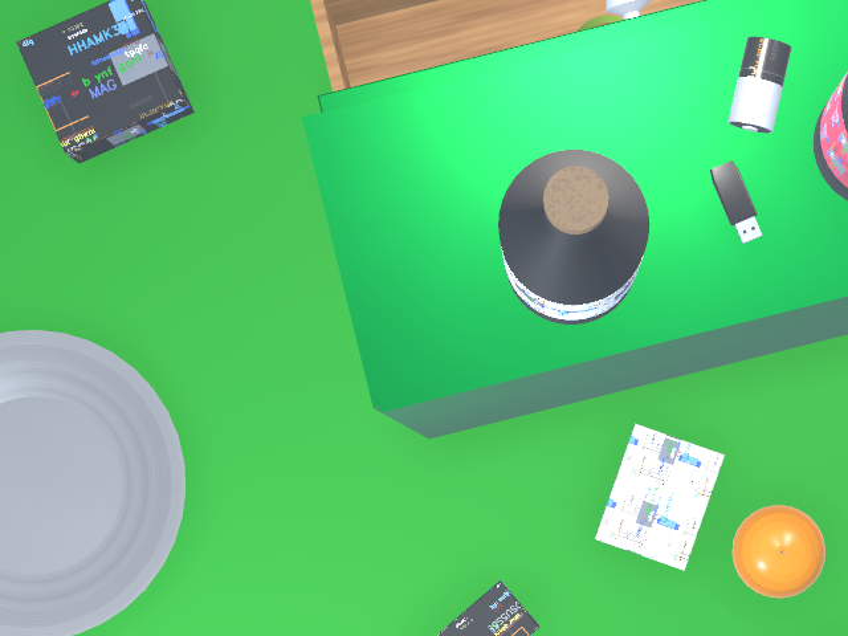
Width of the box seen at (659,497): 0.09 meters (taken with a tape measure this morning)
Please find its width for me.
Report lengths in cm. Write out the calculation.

True size ≈ 9.0 cm (from the question)
No estimate is needed, so the answer is 9.0 cm.
